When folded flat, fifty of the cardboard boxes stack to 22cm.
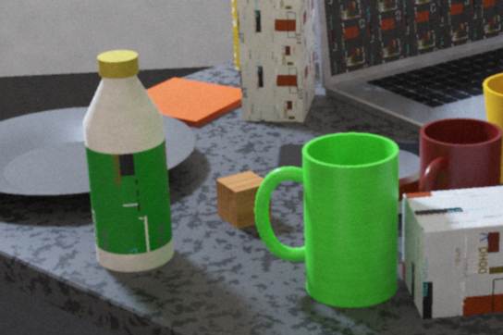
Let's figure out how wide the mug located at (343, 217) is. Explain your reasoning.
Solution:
Distance ≈ 89.8 cm
Endpoints: (256, 220), (398, 220)
Size in the image = 398 - 256 = 142 px
Focal length ≈ 1230 px
Physical size = distance * size in the image / focal length = 89.8 * 142 / 1230 = 10.4 cm
